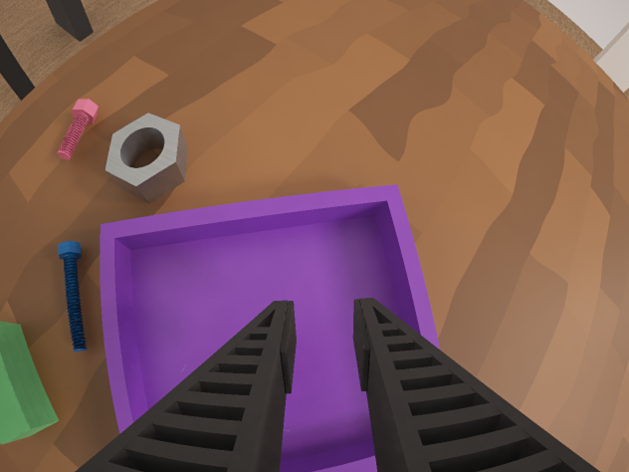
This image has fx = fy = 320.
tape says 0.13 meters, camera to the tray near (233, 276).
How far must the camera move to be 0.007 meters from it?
0.123 meters.
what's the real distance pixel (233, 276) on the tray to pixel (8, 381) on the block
0.114 meters.
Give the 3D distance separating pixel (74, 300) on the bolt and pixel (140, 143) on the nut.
0.08 meters.
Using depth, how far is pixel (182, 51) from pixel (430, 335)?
0.21 meters.
